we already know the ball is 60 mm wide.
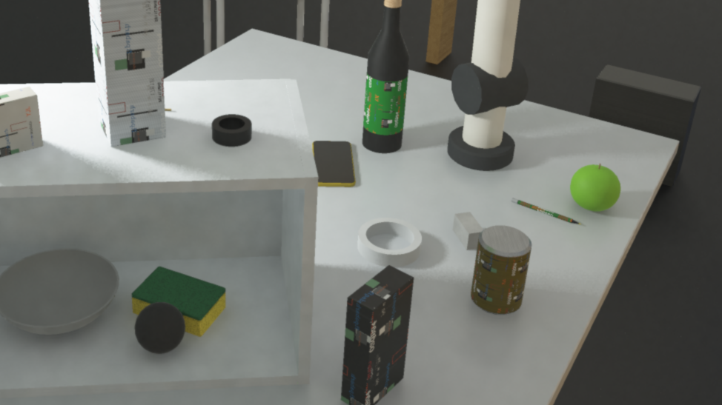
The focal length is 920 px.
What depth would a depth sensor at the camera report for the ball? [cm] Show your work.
Real size ≈ 6.0 cm (your figure)
Edge pixels: (135, 327), (184, 327)
Apparent size = 184 − 135 = 49 px
Distance = focal length × real size / apparent size = 920 × 6.0 / 49 = 112.7 cm
